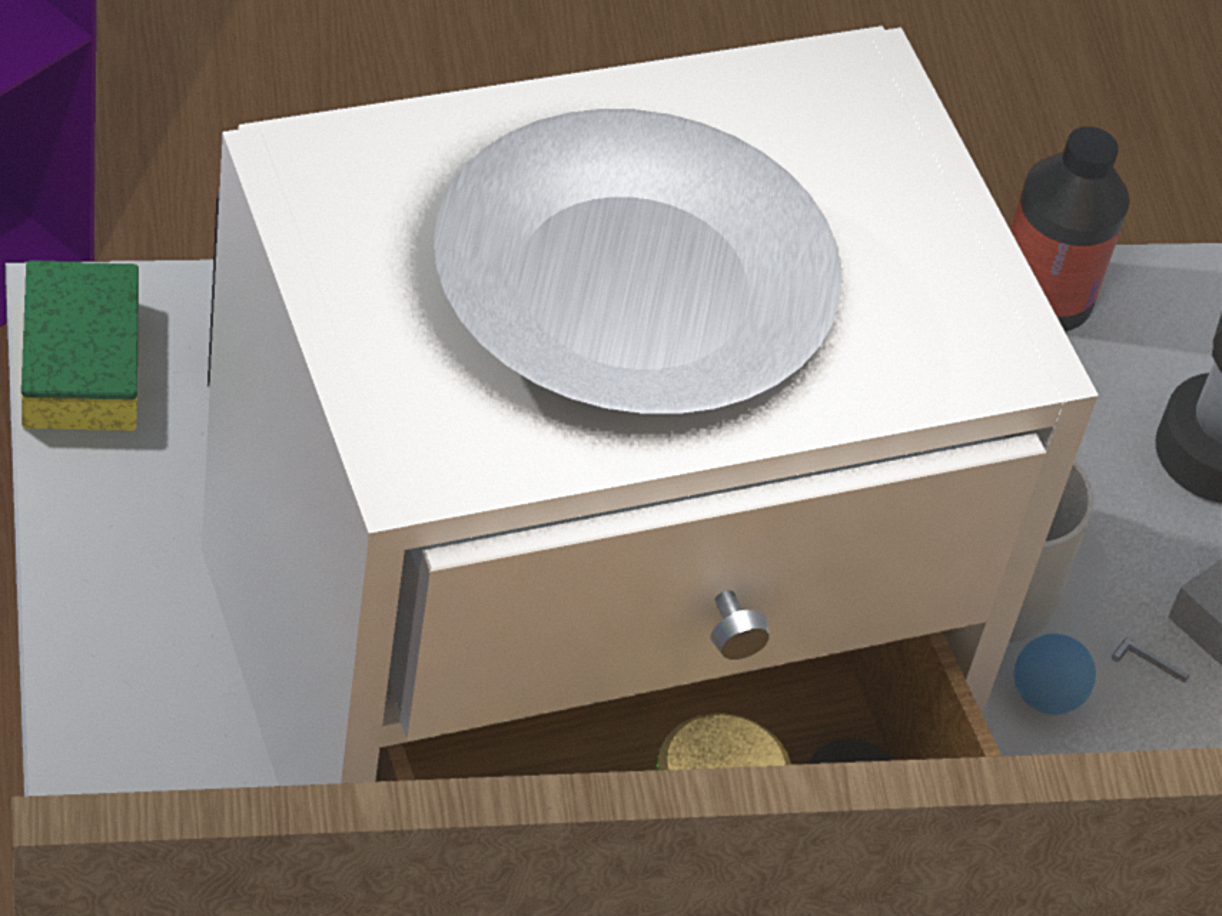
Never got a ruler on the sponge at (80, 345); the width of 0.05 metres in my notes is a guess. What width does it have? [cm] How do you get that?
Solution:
Distance ≈ 193.6 cm
Opposite edges: (23, 344), (136, 346)
Apparent size = √((136 - 23)² + (346 - 344)²) = 113 px
Focal length ≈ 3440 px
Actual size = distance · apparent size / focal length = 193.6 · 113 / 3440 = 6.4 cm
